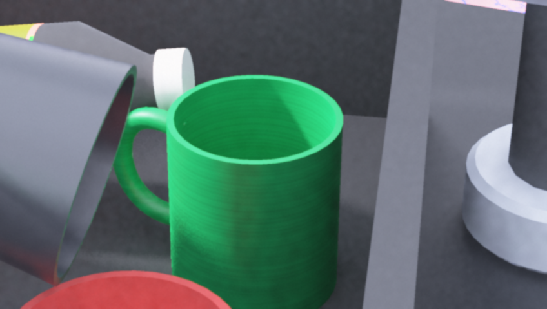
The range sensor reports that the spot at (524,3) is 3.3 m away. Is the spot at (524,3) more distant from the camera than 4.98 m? no
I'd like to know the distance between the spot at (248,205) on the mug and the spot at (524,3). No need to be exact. 2.72 m
